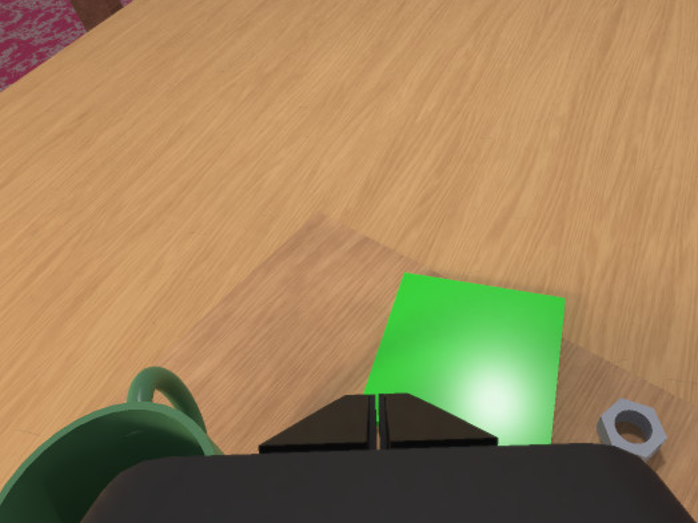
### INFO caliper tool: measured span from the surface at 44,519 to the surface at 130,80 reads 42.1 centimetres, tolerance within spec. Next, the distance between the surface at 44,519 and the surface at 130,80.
42.1 centimetres

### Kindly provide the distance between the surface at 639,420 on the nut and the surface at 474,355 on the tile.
About 7.4 centimetres

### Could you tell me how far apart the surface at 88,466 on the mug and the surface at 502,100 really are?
About 34 centimetres

